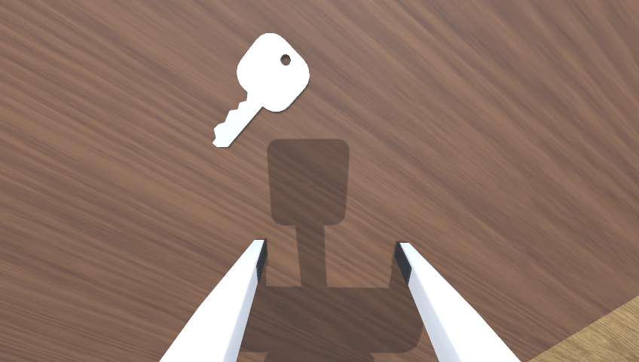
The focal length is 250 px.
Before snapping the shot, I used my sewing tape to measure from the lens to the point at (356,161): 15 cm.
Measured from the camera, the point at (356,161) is 15 cm away.
